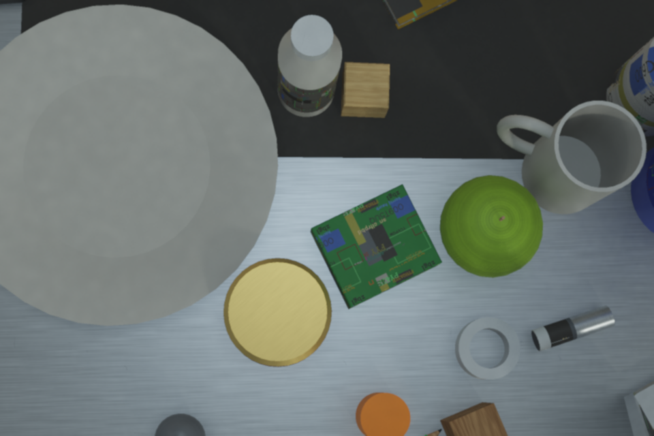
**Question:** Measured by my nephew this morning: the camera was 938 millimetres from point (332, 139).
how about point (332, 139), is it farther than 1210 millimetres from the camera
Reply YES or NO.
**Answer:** NO

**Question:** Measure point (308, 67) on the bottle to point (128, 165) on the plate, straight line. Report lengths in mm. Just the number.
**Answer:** 193

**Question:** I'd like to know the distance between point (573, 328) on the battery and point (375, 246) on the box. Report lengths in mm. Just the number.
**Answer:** 172

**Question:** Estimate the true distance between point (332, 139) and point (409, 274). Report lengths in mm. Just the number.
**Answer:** 131

